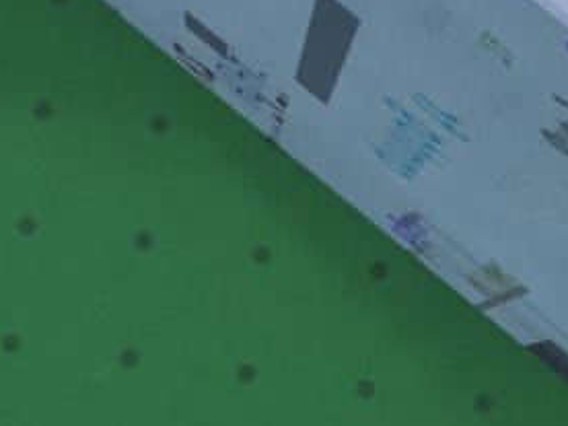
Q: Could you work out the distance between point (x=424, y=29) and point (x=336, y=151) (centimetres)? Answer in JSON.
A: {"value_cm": 12.4}
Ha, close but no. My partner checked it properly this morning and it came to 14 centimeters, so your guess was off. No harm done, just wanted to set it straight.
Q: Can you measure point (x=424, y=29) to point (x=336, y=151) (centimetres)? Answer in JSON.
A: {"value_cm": 14}
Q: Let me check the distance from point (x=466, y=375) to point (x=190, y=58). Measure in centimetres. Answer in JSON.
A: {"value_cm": 8.8}
